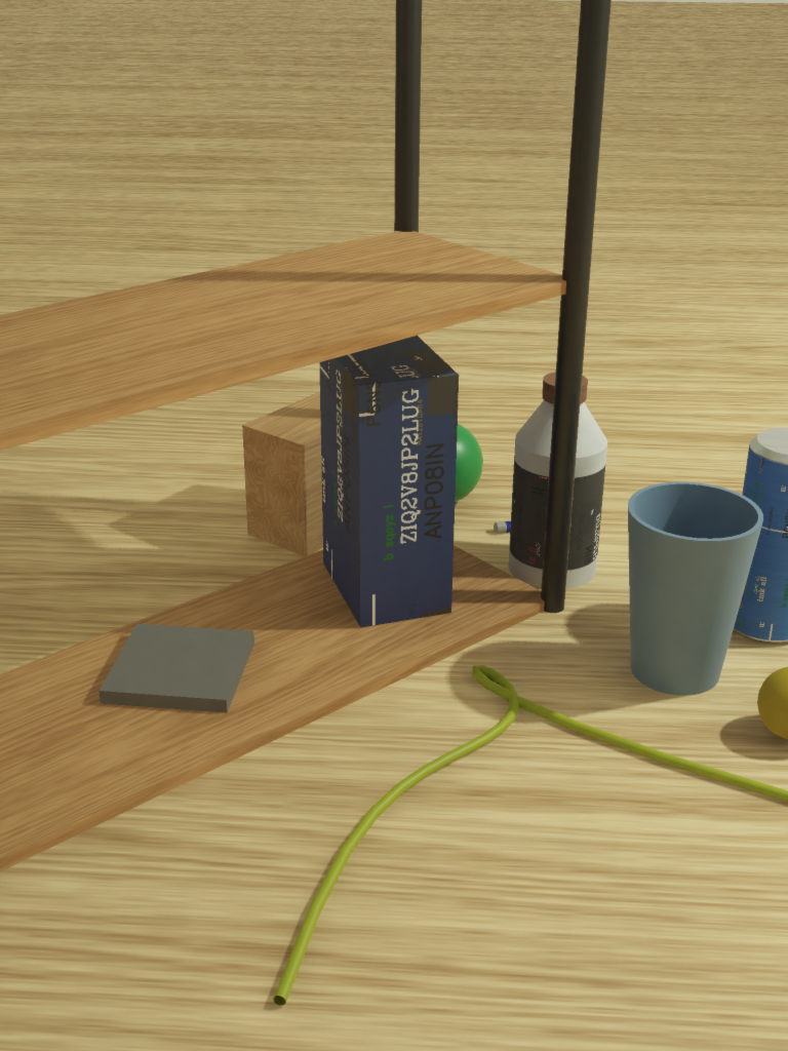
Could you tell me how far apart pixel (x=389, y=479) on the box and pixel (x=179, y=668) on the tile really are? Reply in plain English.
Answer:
The vector from pixel (x=389, y=479) on the box to pixel (x=179, y=668) on the tile has a length of 173 millimetres.
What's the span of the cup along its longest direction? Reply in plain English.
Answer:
The span of the cup along its longest direction is 130 millimetres.
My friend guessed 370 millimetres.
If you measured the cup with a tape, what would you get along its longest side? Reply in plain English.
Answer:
The true length of the cup, not its pixel size, is 130 millimetres.
